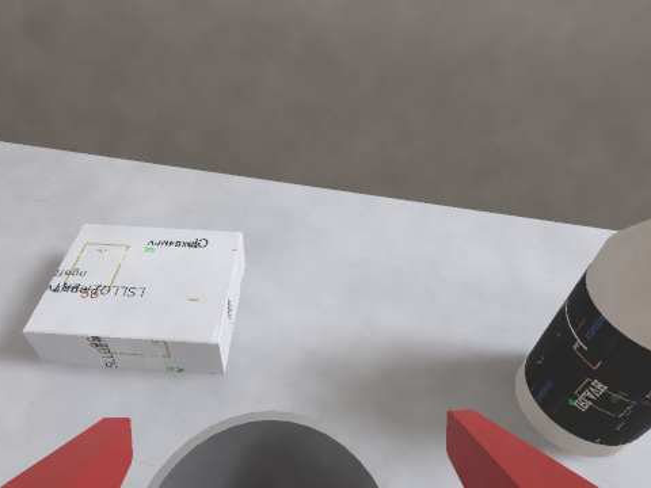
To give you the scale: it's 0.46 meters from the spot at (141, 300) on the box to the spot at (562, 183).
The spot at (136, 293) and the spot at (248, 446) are 0.111 meters apart.
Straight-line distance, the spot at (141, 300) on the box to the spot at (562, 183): 0.46 meters.
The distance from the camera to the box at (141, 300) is 0.206 meters.
